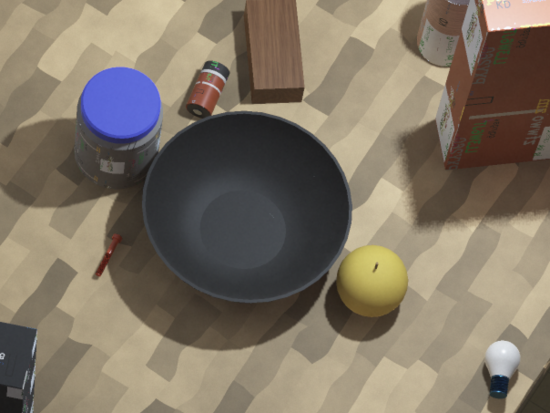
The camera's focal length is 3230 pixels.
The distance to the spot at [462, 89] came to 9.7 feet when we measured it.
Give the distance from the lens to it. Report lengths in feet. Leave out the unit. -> 9.7
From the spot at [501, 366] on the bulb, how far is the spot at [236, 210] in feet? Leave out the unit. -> 1
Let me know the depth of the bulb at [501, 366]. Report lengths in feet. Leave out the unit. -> 9.7
